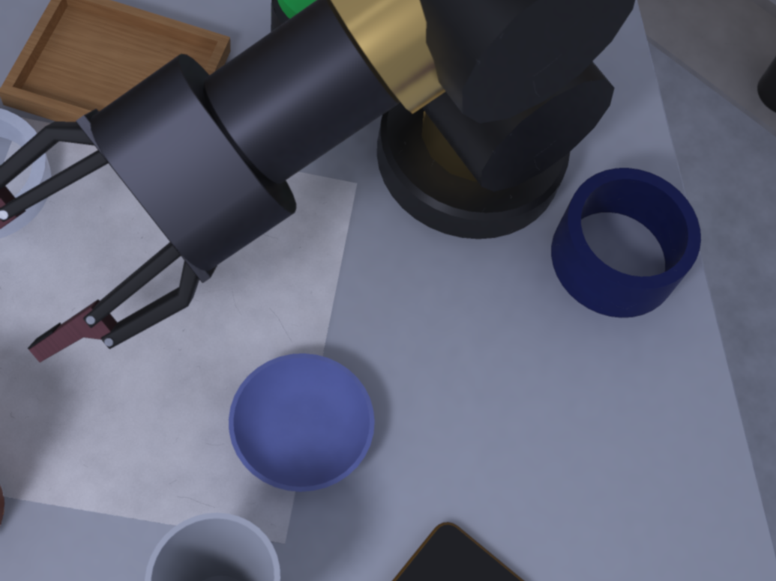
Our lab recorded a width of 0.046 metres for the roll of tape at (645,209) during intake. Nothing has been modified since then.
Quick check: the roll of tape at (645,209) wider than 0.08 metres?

No

